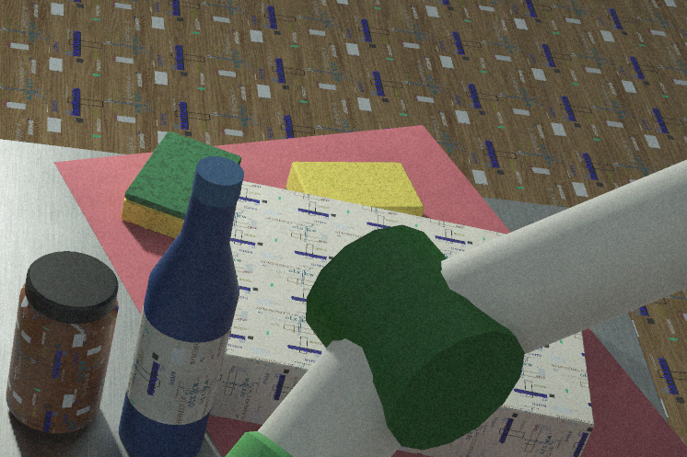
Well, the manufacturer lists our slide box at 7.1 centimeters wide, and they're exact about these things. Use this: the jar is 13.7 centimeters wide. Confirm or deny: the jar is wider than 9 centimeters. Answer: Yep
